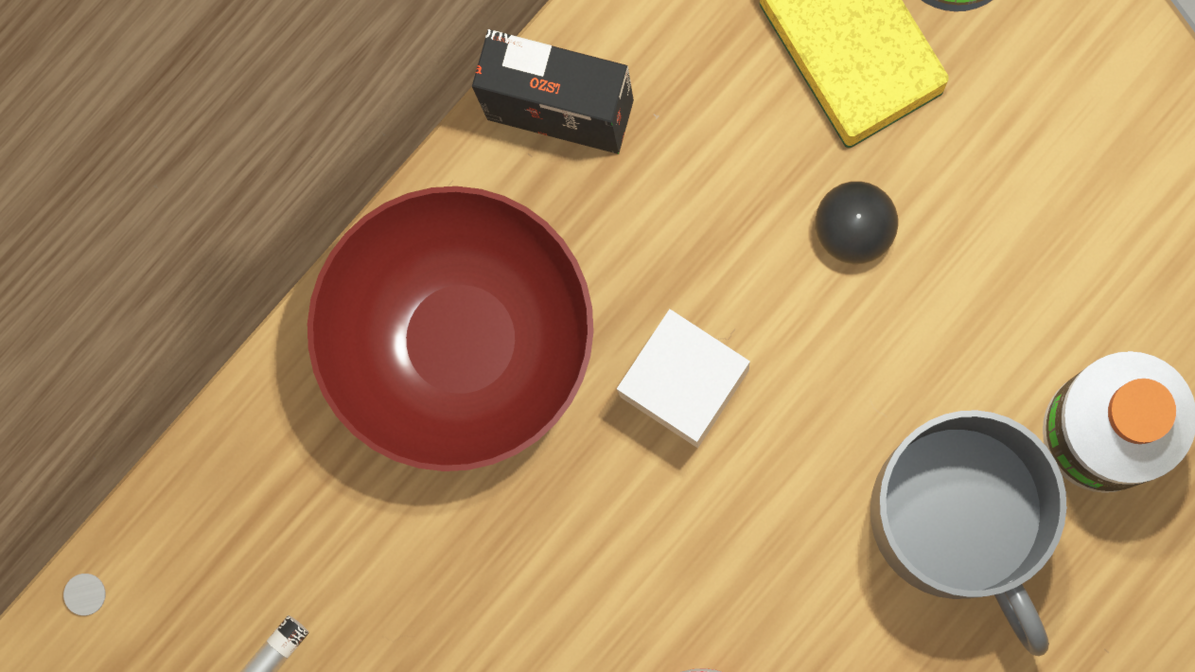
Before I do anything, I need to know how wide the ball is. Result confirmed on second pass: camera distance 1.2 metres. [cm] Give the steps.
Distance = 120.0 cm (from the question)
Edges: (819, 241), (894, 204)
Span in the image = √((894 - 819)² + (241 - 204)²) = 84 px
Focal length ≈ 2590 px
Physical span = distance · span in the image / focal length = 120.0 · 84 / 2590 = 3.9 cm
